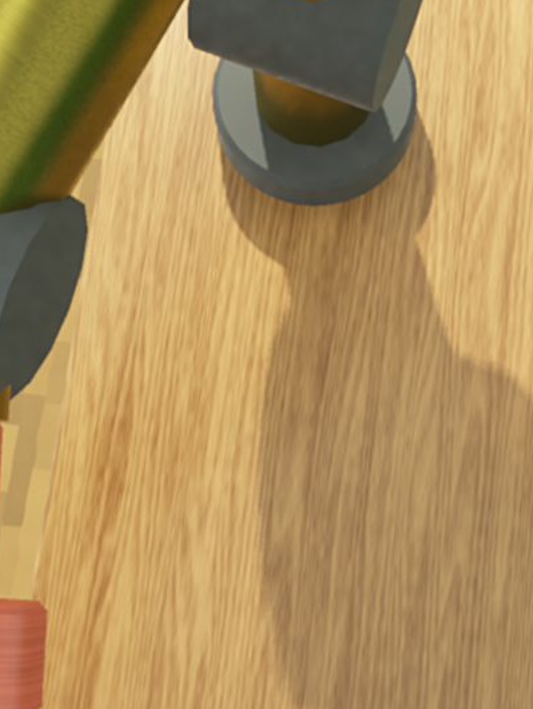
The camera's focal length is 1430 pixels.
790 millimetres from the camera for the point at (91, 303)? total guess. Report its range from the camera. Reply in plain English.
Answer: About 883 millimetres.
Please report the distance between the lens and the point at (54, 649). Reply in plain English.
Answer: Roughly 829 millimetres.
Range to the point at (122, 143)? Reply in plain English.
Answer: Roughly 910 millimetres.
